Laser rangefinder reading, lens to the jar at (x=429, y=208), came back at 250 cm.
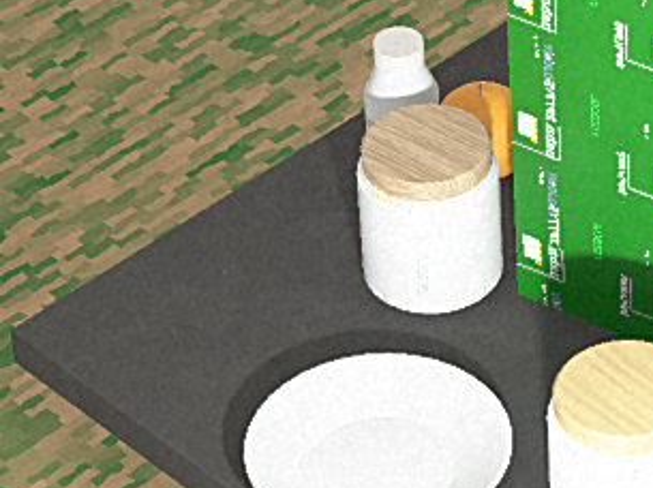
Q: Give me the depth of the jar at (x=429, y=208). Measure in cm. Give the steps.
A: Distance from the camera = 250.0 cm, as given
Answer: 250.0 cm
